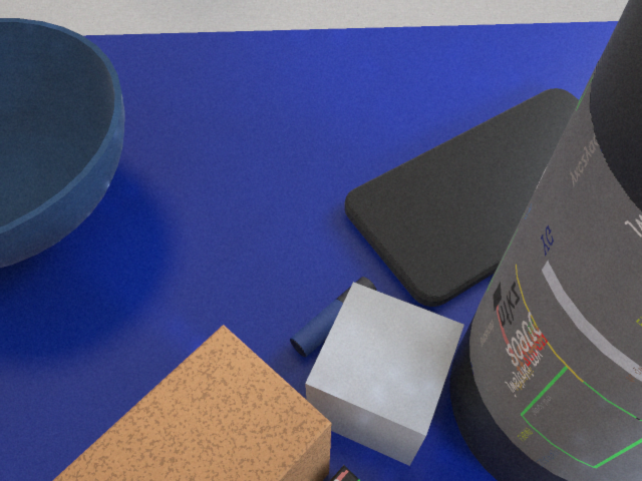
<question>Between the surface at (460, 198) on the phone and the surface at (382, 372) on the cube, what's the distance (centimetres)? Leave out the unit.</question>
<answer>11.8</answer>
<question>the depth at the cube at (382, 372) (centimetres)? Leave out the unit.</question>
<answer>20.4</answer>
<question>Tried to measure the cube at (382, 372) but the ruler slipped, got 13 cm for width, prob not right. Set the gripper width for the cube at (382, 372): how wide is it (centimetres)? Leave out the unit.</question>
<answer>4.3</answer>
